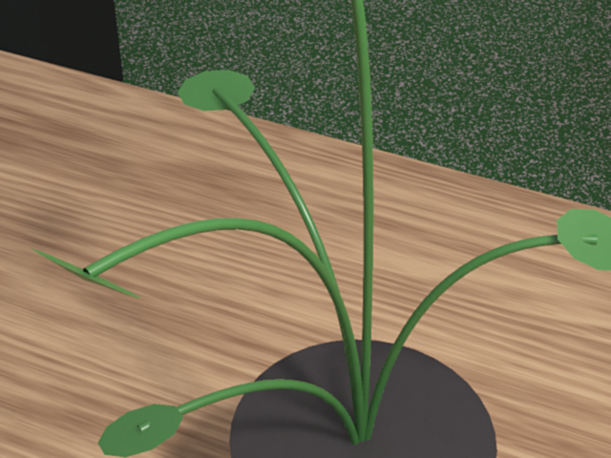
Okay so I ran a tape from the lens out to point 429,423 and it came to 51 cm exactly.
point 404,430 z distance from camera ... 50.7 cm
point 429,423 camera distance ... 51 cm
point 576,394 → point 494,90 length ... 129.7 cm
